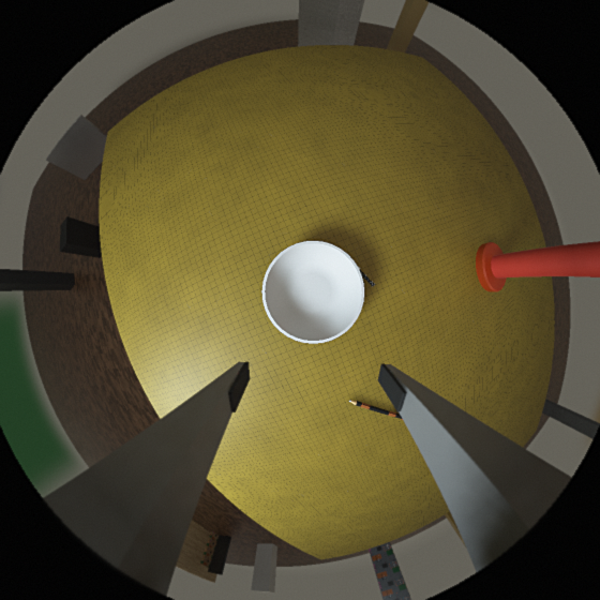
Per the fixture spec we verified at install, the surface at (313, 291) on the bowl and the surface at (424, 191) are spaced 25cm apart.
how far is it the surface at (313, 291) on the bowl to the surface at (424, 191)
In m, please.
0.25 metres
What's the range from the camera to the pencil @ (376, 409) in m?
roughly 0.255 metres
